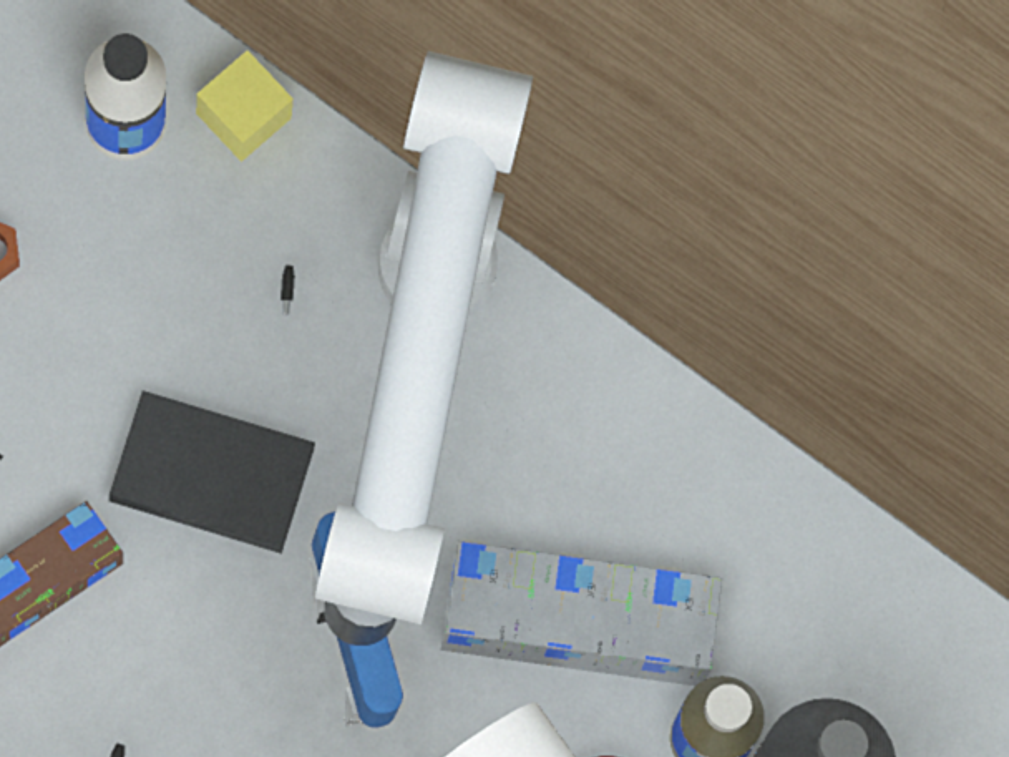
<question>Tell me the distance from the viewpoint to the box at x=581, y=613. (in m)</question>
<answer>3.72</answer>
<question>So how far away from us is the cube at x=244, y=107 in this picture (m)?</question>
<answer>3.8</answer>
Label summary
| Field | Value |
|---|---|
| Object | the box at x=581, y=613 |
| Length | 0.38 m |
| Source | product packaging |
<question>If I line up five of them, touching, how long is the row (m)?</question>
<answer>1.9</answer>
